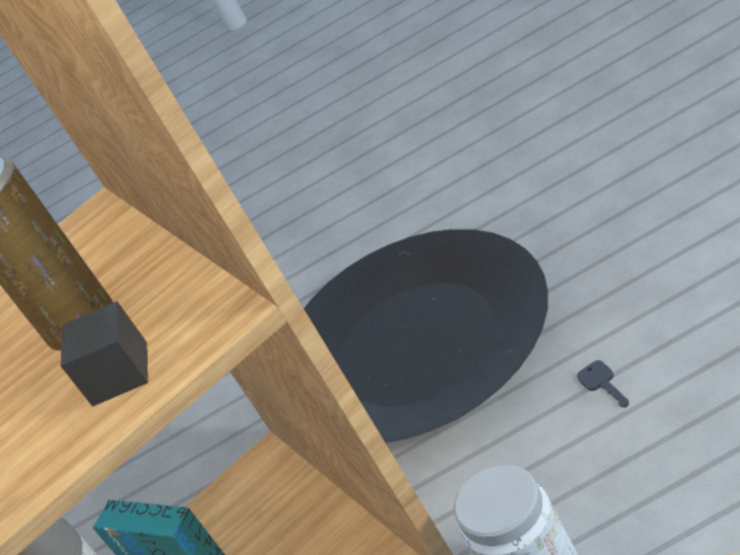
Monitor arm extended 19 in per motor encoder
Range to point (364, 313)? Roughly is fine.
52 in

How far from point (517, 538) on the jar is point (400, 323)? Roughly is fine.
14 in

